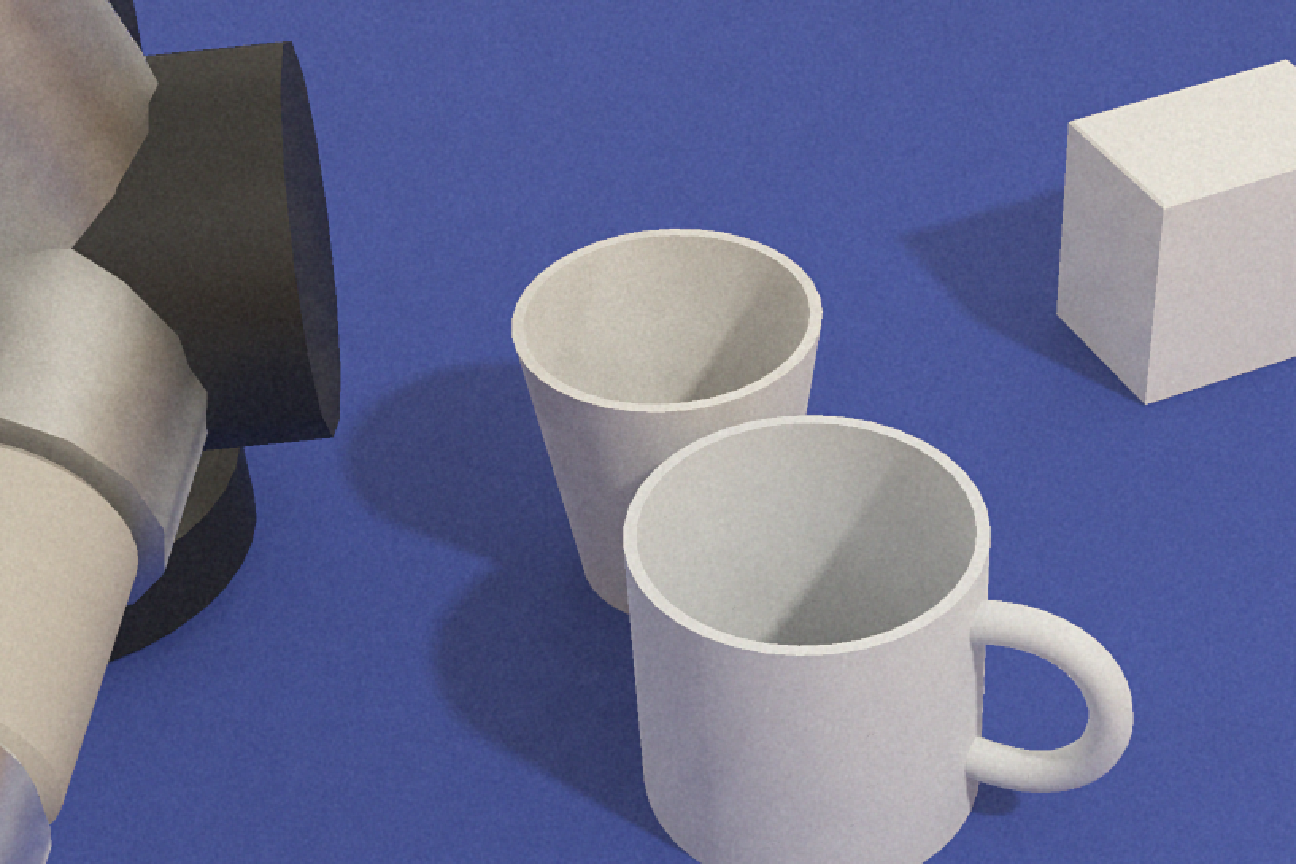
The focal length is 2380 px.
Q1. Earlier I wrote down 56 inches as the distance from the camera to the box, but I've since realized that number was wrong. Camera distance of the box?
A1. Its depth is about 25.9 inches.

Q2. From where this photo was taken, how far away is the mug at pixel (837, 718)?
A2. It's roughly 20.6 inches from the lens.

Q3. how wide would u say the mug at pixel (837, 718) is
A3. roughly 3.7 inches

